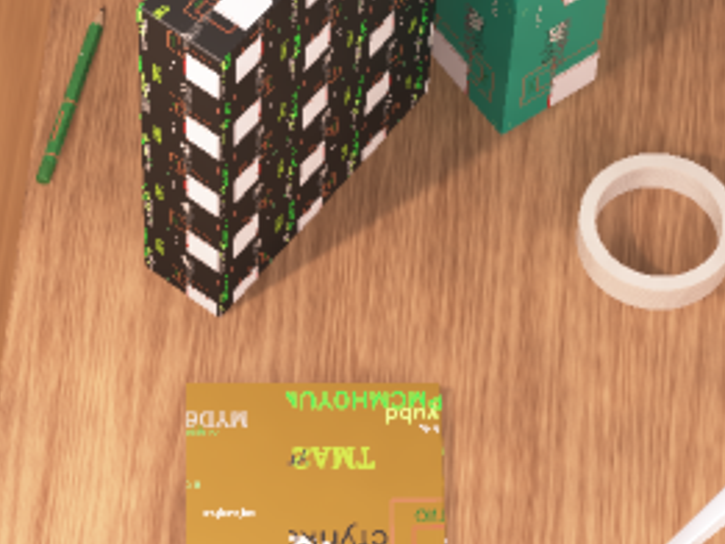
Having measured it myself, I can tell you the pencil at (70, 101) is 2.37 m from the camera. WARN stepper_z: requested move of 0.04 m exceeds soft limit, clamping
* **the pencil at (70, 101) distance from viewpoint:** 2.37 m.
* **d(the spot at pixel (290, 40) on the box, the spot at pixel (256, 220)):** 0.16 m.
